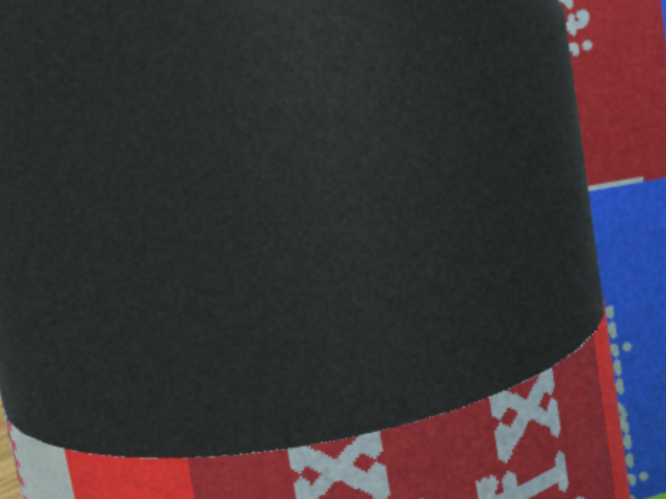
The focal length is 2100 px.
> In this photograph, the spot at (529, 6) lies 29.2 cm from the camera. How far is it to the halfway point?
14.6 cm
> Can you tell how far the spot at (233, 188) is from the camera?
27 cm
